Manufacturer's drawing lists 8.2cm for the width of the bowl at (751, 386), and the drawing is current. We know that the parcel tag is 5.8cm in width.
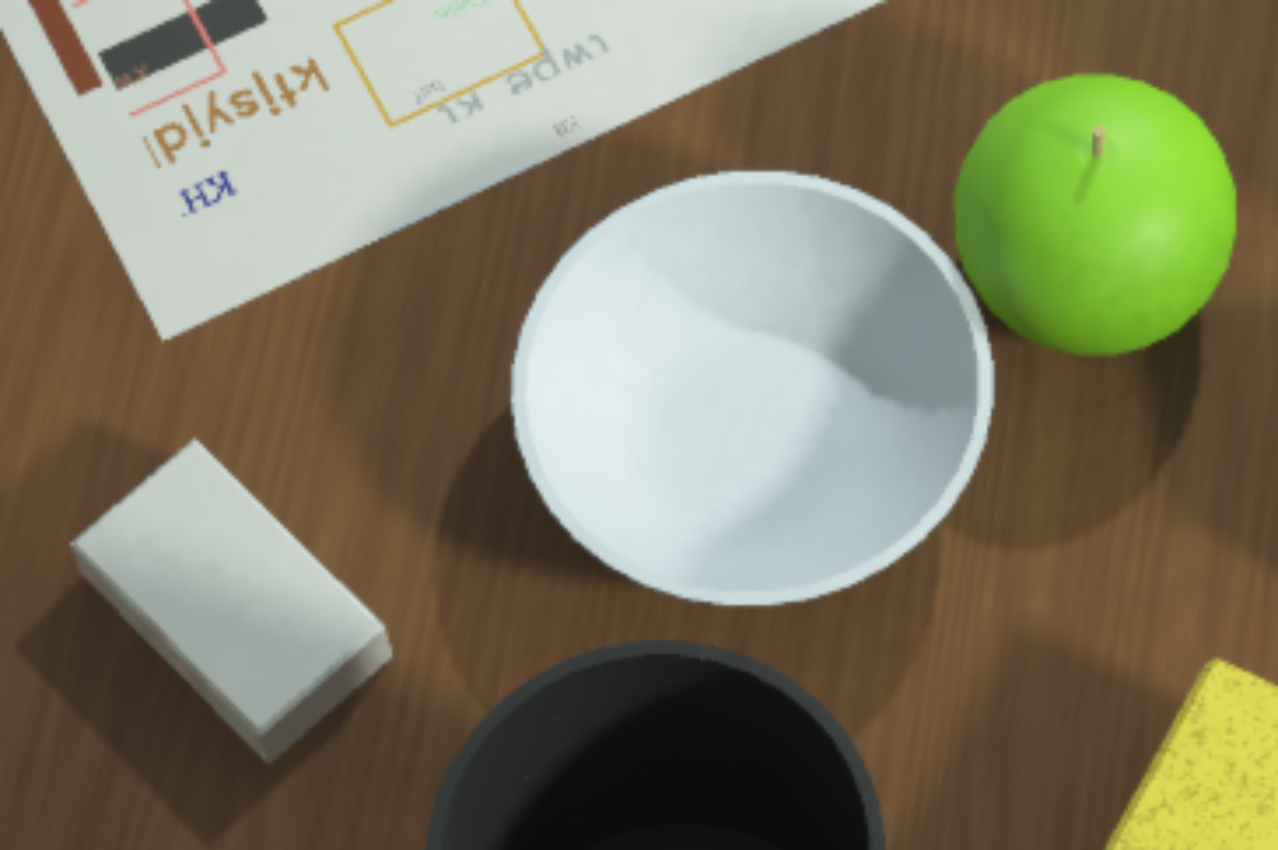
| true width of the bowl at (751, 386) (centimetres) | 8.2 |
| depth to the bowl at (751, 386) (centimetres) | 85.2 |
